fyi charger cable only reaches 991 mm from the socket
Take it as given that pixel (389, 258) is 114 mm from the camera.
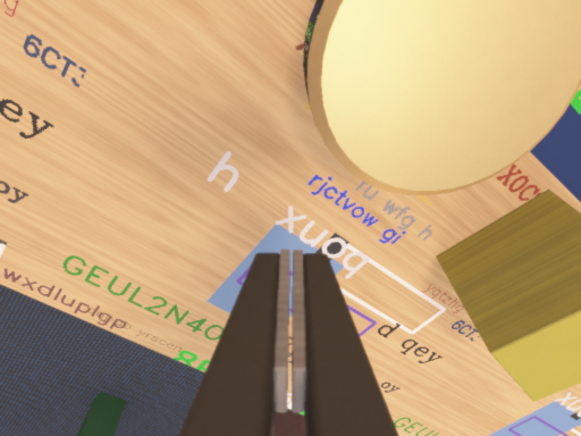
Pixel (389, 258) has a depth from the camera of 114 mm.
